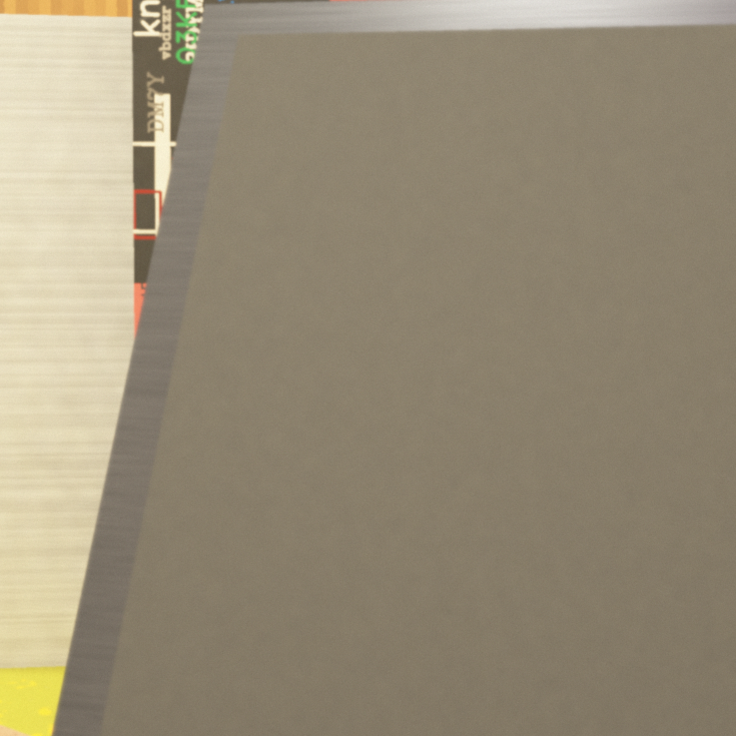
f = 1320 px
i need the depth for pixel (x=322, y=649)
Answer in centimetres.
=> 21.9 centimetres.
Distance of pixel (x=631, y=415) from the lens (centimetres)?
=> 22.2 centimetres.
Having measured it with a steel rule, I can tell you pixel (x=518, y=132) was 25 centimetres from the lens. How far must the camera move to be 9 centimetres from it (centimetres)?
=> 16 centimetres.
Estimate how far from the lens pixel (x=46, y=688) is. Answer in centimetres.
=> 44.4 centimetres.
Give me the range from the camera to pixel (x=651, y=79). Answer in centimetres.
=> 24.8 centimetres.
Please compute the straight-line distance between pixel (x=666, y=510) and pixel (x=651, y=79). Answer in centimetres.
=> 8.3 centimetres.
